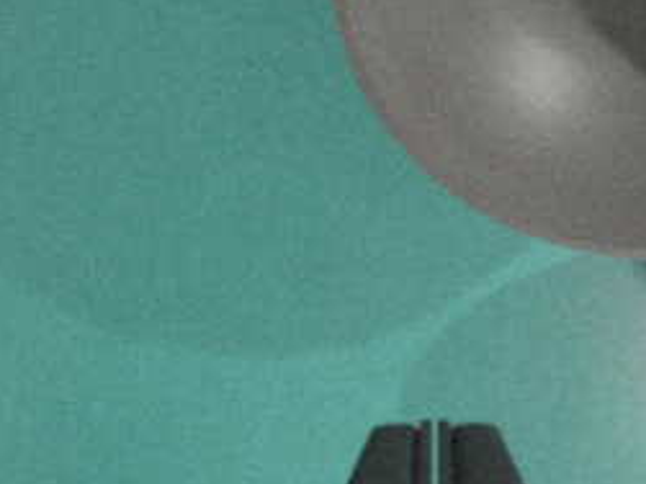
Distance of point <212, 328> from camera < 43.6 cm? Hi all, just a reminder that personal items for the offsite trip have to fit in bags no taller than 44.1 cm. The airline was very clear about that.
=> Yes
